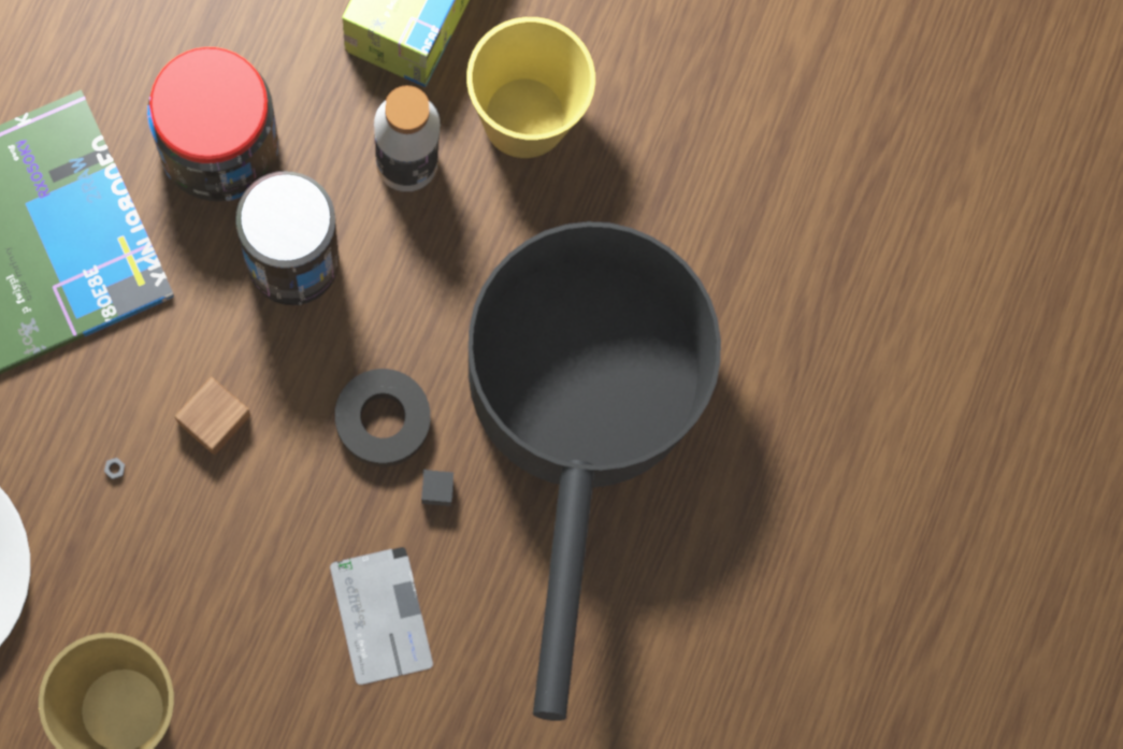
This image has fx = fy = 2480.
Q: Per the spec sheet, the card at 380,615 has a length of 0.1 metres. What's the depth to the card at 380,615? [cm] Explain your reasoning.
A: True size ≈ 10.0 cm (as stated)
Endpoints: (367, 554), (395, 675)
Size in the image = √((395 - 367)² + (675 - 554)²) = 124 px
Depth = focal length · true size / size in the image = 2480 · 10.0 / 124 = 200.0 cm
